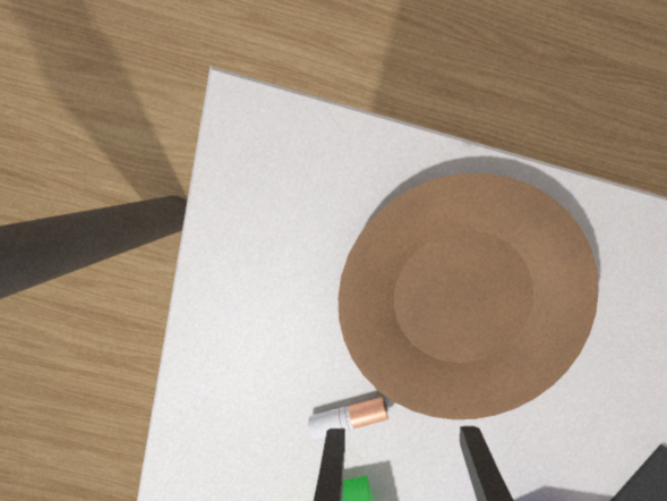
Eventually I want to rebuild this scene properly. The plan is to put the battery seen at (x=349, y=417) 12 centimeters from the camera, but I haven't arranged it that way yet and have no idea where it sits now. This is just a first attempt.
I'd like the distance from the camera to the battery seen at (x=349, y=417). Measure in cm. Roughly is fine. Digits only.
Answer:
24
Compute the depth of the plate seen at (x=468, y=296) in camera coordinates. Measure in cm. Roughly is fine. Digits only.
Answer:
23
